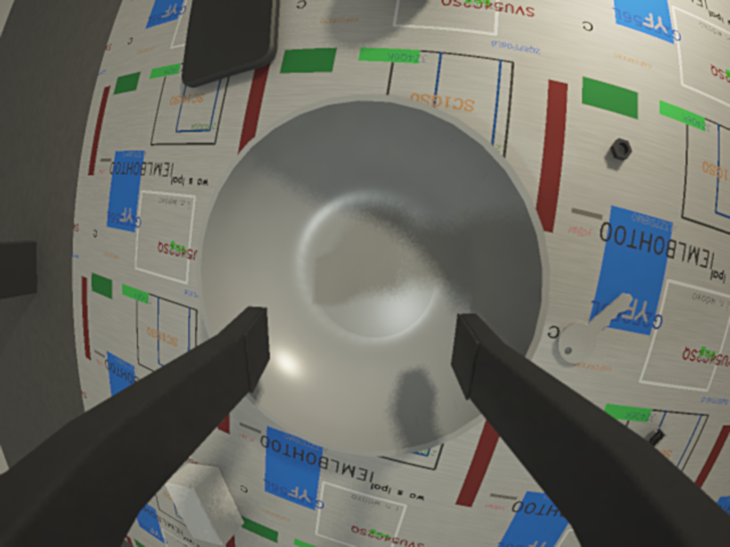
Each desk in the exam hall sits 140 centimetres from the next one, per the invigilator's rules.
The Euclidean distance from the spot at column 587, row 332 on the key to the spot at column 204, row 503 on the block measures 26.1 centimetres.
